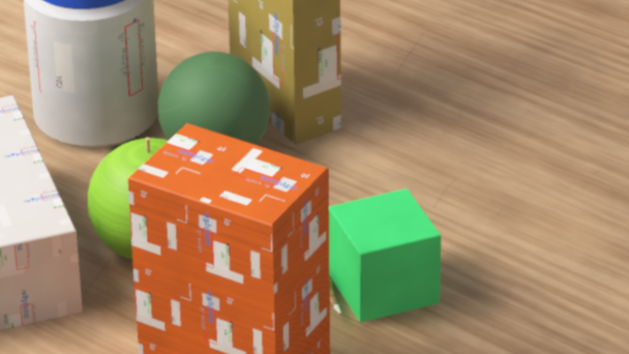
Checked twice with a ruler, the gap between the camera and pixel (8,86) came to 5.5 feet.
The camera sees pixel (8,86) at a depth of 5.5 feet.
